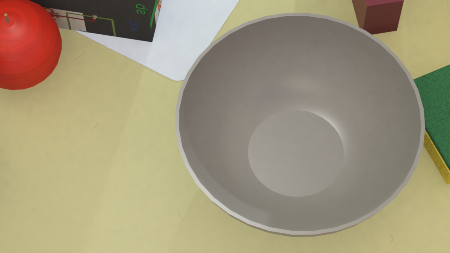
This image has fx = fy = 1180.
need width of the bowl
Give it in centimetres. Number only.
19
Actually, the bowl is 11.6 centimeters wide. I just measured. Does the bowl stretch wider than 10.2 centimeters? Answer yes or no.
yes
